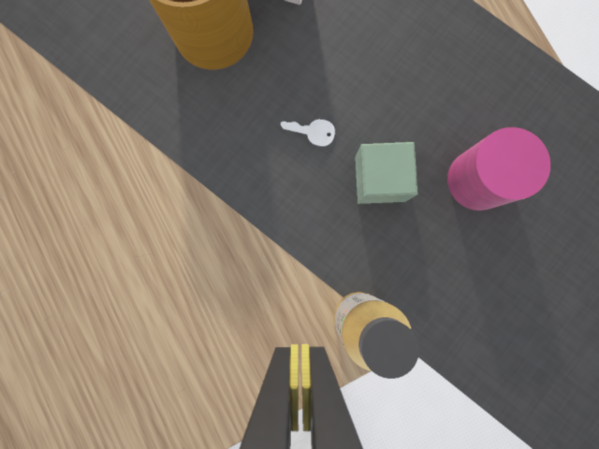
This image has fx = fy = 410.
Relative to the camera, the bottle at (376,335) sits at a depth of 22 centimeters.
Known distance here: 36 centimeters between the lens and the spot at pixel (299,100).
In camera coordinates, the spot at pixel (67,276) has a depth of 35 centimeters.
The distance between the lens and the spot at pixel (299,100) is 36 centimeters.
